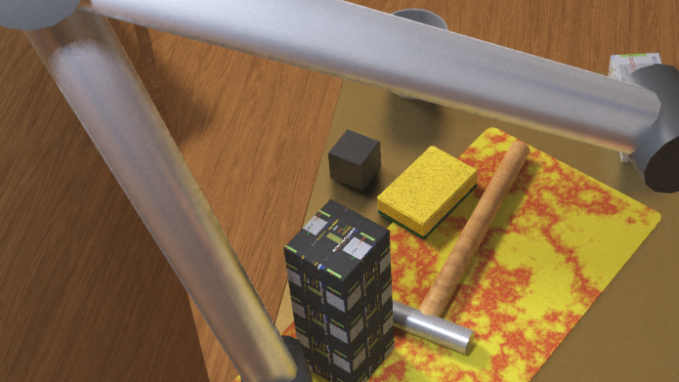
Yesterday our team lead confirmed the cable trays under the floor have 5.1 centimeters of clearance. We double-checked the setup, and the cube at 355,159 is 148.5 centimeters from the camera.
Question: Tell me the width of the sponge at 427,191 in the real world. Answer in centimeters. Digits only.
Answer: 7.9

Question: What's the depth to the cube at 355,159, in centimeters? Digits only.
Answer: 148.5

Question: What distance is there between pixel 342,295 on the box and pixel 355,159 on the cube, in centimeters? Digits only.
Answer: 34.4

